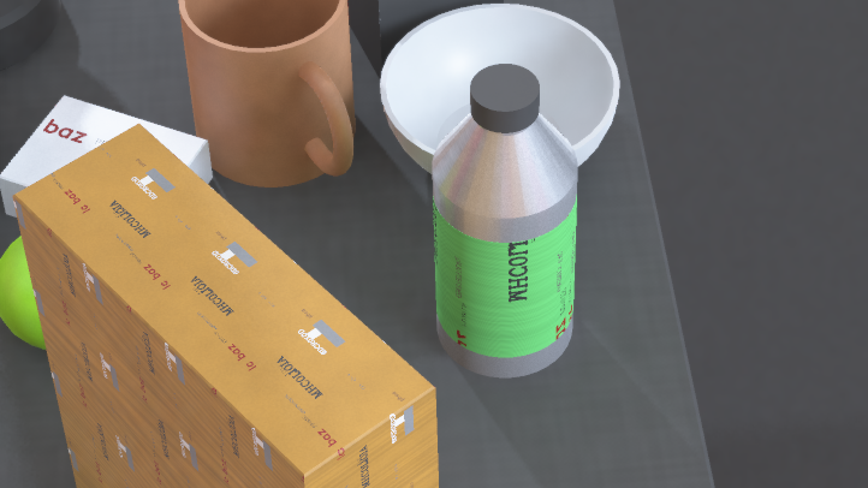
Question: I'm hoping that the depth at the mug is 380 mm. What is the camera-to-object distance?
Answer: 1123 mm

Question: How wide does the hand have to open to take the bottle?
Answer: 63 mm

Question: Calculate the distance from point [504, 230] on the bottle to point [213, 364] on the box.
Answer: 231 mm

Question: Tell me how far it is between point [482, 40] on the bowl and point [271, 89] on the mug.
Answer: 135 mm

